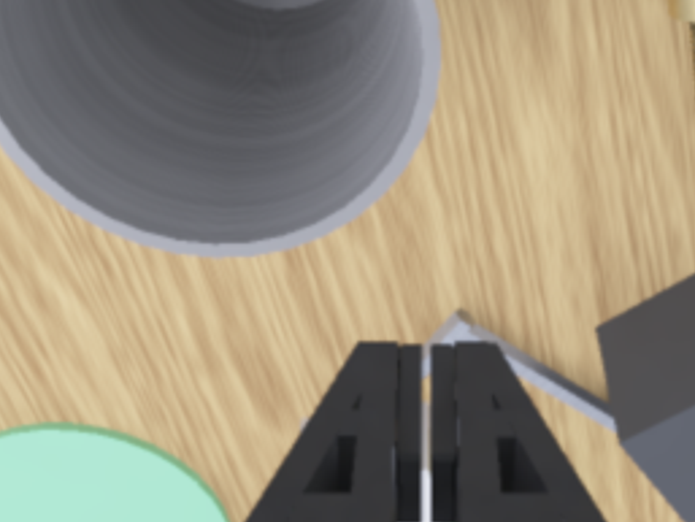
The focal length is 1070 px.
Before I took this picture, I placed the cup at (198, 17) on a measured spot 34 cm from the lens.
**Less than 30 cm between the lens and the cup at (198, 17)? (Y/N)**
N

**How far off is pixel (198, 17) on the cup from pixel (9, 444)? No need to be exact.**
23 cm

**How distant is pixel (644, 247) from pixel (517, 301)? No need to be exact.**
5 cm

